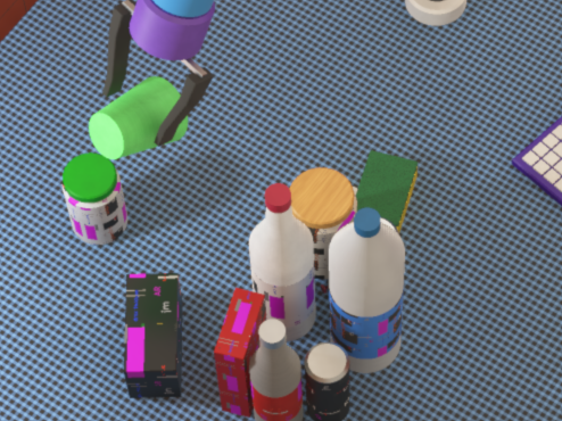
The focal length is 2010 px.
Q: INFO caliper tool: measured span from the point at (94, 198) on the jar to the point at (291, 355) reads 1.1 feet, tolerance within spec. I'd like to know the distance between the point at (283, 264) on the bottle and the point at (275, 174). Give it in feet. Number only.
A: 1
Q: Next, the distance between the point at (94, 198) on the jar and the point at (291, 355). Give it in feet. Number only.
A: 1.1
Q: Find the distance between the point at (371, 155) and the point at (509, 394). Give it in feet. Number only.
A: 1.2
